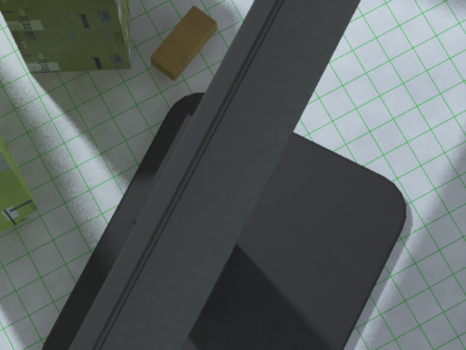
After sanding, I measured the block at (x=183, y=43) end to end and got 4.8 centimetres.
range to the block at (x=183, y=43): 95.6 centimetres
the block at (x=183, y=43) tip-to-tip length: 4.8 centimetres
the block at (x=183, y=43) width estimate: 2.2 centimetres
